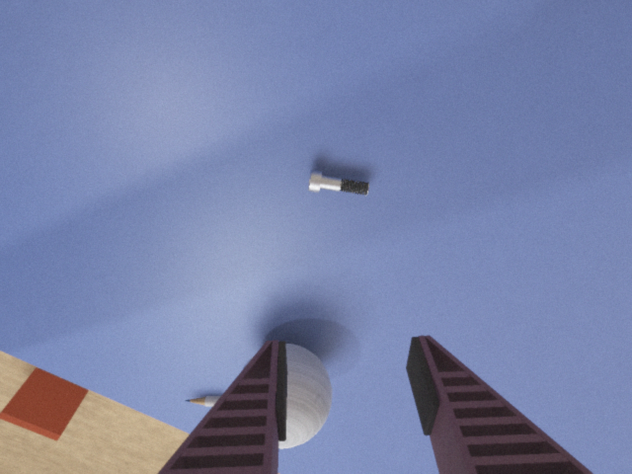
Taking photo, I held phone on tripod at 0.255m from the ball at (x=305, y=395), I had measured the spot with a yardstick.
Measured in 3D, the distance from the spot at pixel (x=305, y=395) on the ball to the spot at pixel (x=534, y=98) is 0.212m.
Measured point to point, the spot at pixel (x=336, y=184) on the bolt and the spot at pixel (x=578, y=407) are 0.282m apart.
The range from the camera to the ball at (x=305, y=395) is 0.255m.
